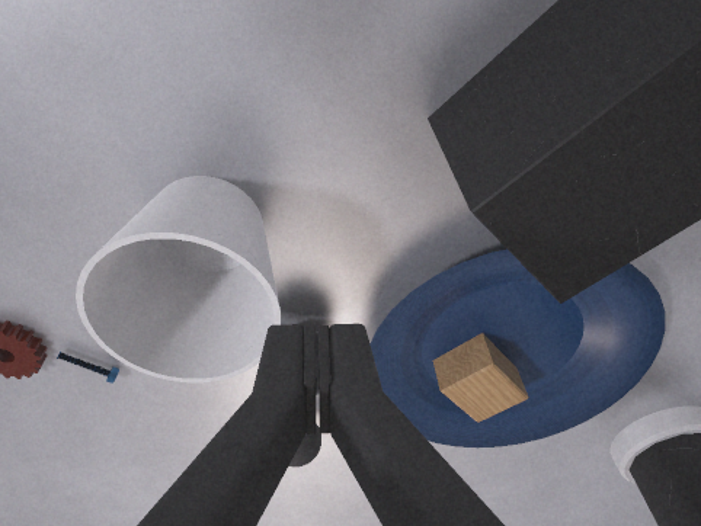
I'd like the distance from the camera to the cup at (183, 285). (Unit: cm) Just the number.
28.9
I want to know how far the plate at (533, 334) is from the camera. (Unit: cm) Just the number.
34.9
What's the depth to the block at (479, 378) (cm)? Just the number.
32.7
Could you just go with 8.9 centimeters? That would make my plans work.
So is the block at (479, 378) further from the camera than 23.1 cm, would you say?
Yes.
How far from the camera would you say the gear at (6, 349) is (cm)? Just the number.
32.2
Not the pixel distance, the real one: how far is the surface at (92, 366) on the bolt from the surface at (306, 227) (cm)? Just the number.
18.7
